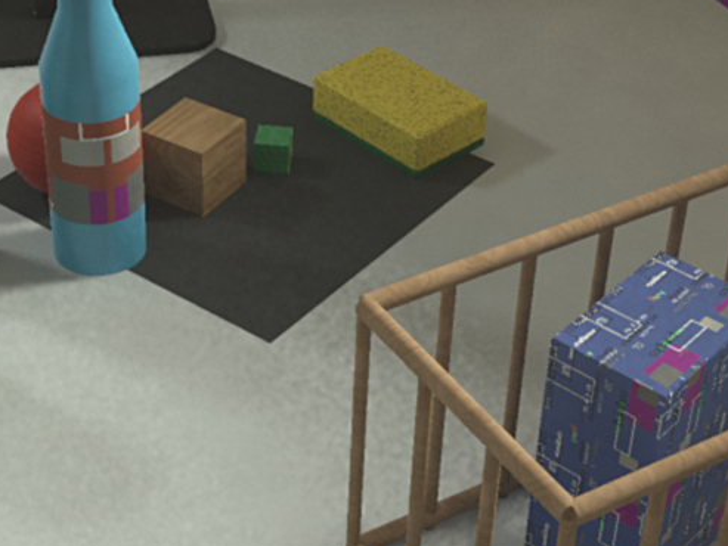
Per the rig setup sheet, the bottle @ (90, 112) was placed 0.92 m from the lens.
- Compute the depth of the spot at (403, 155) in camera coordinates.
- The camera is 1.071 m from the spot at (403, 155).
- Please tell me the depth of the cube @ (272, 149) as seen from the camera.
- The camera is 1.063 m from the cube @ (272, 149).
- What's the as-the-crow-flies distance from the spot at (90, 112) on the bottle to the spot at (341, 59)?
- 0.301 m
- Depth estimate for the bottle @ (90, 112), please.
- You said it's 0.92 m.
